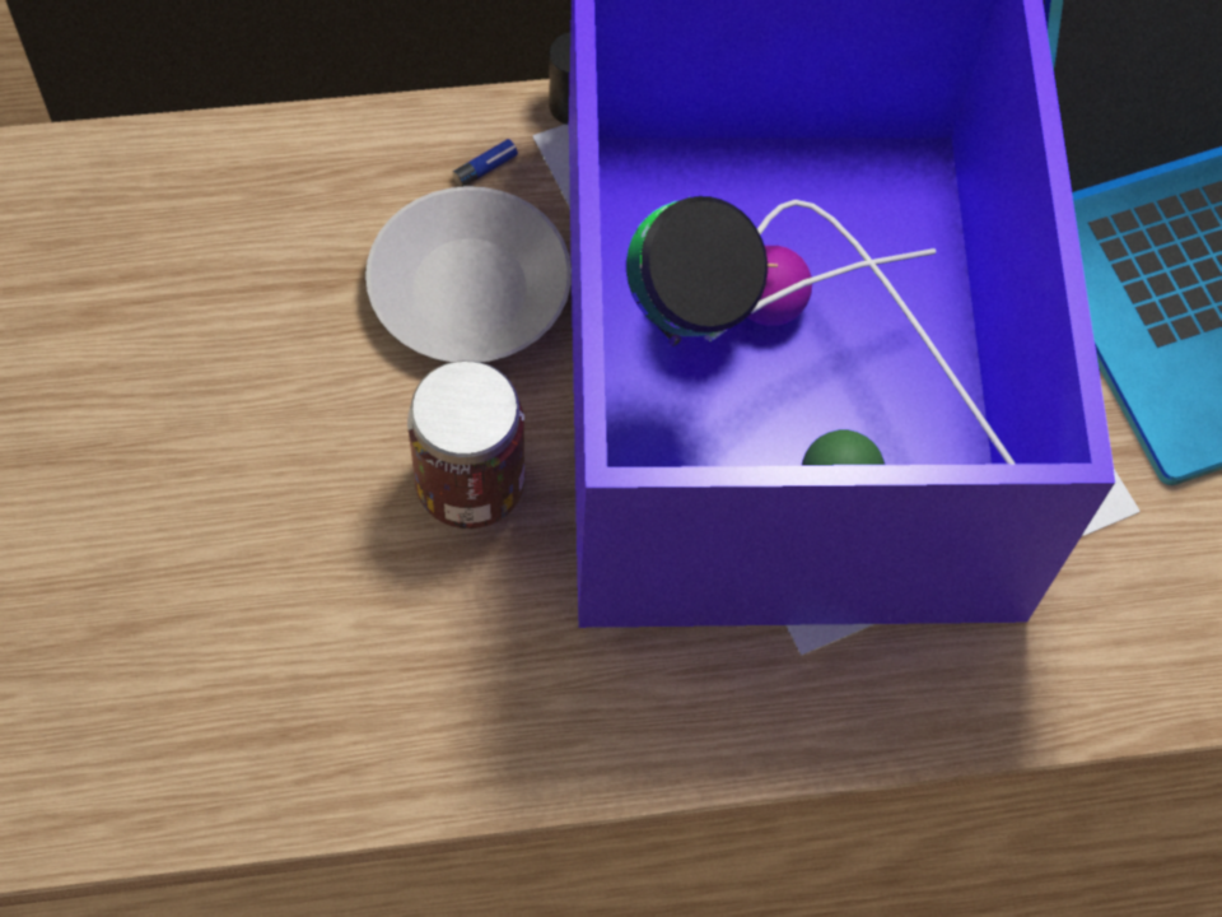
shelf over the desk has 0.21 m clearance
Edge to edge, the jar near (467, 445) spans 0.072 m.
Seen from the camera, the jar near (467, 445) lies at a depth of 1.219 m.
